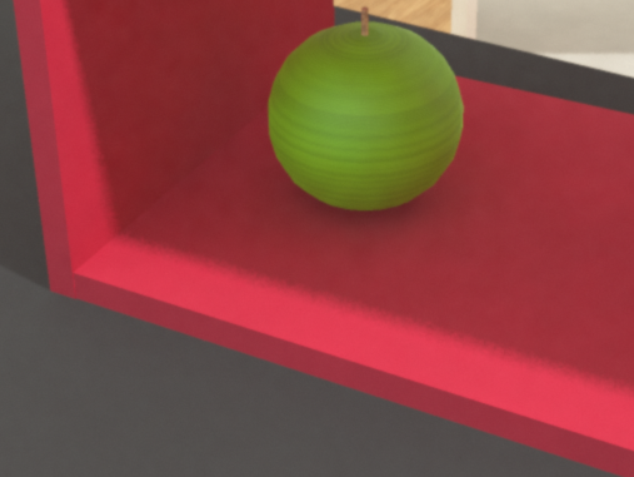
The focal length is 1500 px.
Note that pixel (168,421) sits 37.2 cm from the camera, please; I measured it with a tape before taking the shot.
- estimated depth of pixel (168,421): 37.2 cm
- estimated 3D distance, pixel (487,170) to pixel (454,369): 9.7 cm
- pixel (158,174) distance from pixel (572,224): 12 cm
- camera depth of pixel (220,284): 40.6 cm
